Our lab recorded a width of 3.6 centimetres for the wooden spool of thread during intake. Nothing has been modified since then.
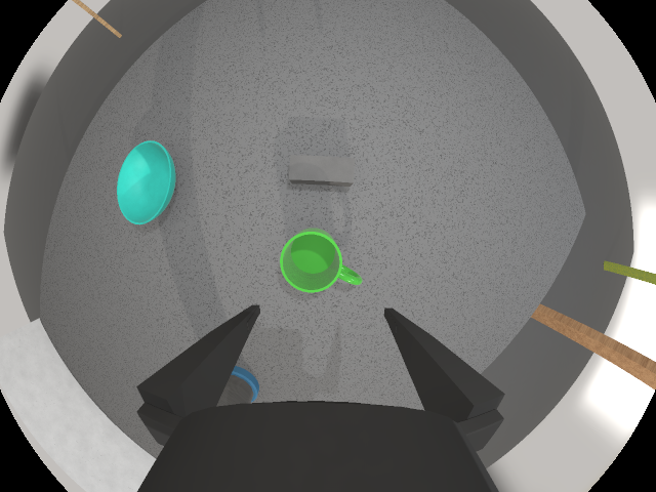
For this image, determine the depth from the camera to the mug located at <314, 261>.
Depth: 32 centimetres.
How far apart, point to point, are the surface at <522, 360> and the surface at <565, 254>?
It's about 163.7 centimetres.
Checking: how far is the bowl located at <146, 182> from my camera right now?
Its depth is about 29 centimetres.
